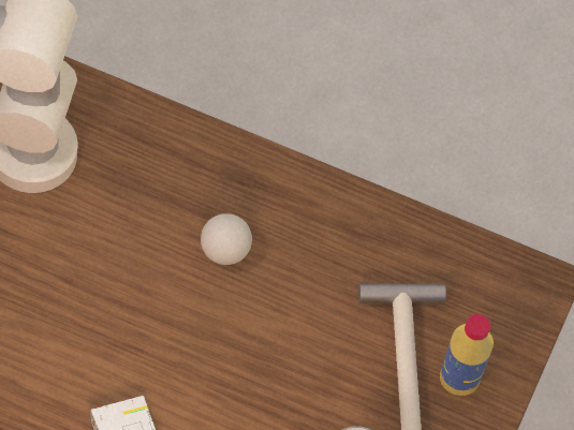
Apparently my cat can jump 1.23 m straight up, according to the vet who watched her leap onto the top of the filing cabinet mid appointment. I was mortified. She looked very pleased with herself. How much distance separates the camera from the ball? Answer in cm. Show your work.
Physical size ≈ 6.5 cm
Opposite edges: (201, 239), (251, 239)
Apparent size = 251 − 201 = 50 px
Focal length ≈ 2520 px
Distance from the camera = focal length × physical size / apparent size = 2520 × 6.5 / 50 = 327.6 cm
